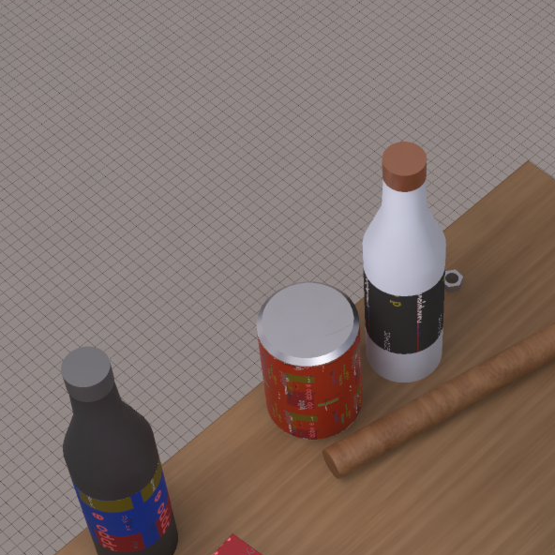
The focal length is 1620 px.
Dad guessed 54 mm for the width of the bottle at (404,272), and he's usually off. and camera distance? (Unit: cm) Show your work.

Real span ≈ 5.8 cm
Opposite edges: (363, 262), (444, 262)
Apparent span = 444 − 363 = 81 px
Distance = focal length × real span ÷ apparent span = 1620 × 5.8 ÷ 81 = 116.0 cm
